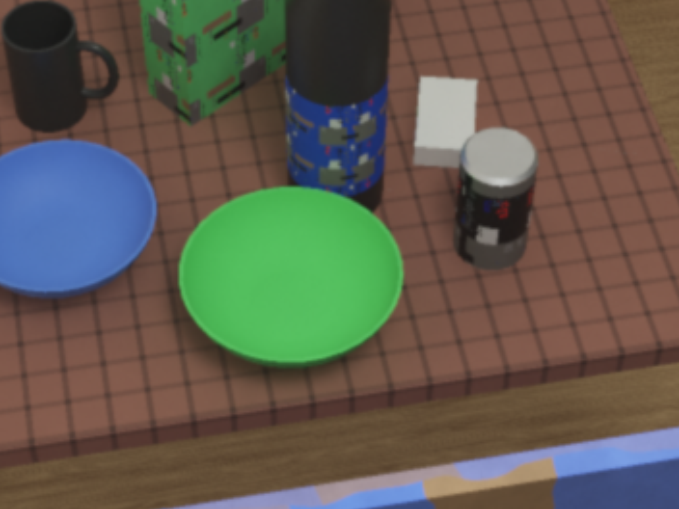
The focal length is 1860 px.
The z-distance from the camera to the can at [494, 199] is 1.57 m.
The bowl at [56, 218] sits 1.68 m from the camera.
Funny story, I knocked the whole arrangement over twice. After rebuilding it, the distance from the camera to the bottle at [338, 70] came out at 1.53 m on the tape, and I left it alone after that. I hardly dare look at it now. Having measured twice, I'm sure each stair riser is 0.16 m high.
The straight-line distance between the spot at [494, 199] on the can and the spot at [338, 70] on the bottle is 0.17 m.
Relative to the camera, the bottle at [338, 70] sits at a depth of 1.53 m.
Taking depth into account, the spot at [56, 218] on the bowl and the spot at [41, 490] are 0.84 m apart.
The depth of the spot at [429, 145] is 1.71 m.
